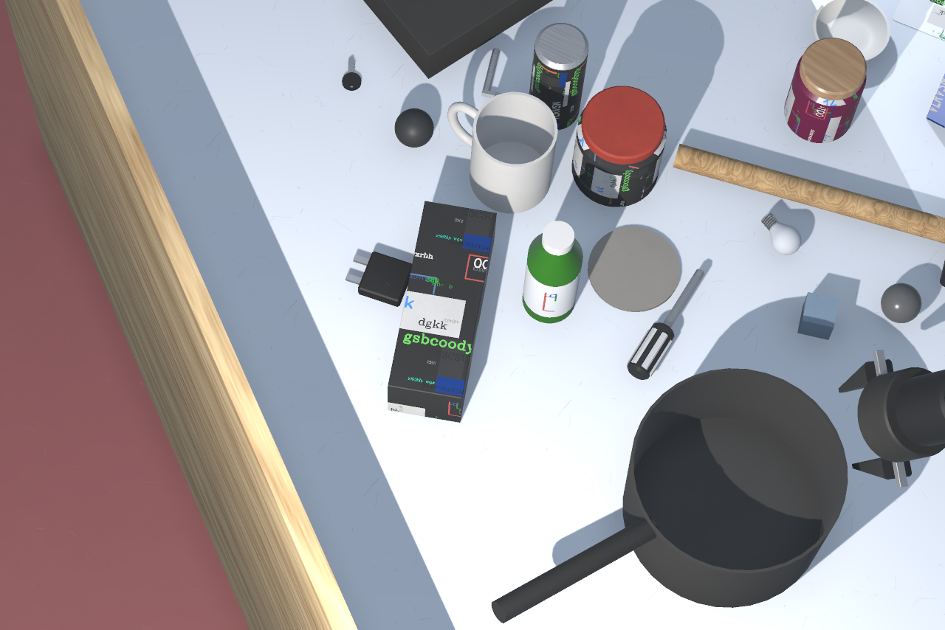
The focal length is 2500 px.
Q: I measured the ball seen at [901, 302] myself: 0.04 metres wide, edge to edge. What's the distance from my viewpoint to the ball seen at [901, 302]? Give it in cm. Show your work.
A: Actual size ≈ 4.0 cm (as stated)
Endpoints: (881, 303), (921, 303)
Size in the image = 921 − 881 = 40 px
Depth = focal length × actual size ÷ size in the image = 2500 × 4.0 ÷ 40 = 250.0 cm
